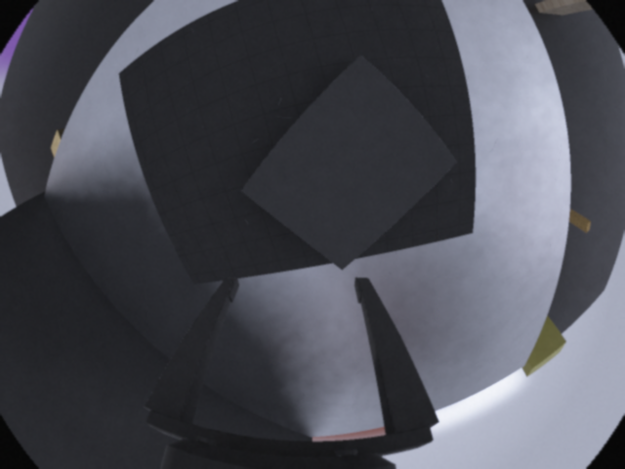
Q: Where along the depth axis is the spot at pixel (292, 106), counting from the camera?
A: about 0.2m
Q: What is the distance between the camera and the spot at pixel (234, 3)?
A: about 0.14m
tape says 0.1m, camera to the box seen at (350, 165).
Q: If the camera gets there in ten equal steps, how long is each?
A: 0.01m
